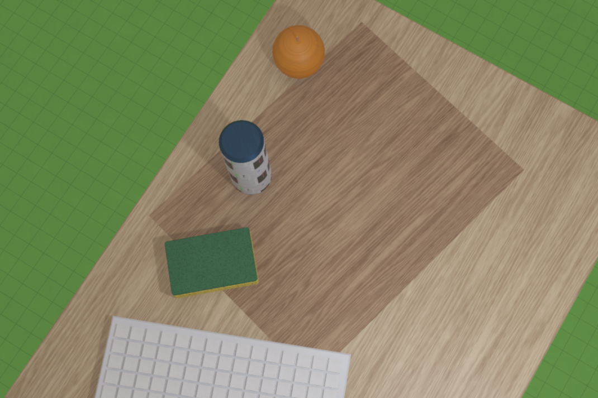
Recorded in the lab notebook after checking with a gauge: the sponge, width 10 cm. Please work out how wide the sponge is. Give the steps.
True size = 10.0 cm (your figure)
So the width is 10.0 cm.
